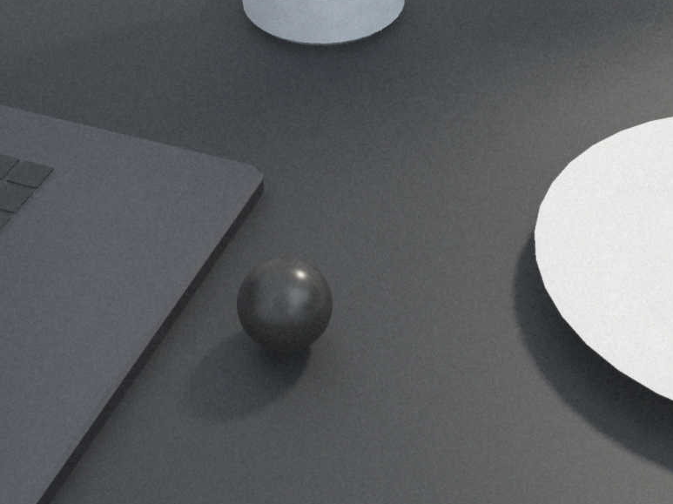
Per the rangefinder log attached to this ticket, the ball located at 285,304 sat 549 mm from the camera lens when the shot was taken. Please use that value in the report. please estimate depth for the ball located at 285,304 549 mm
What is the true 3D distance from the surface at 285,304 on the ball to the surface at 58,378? 96 mm
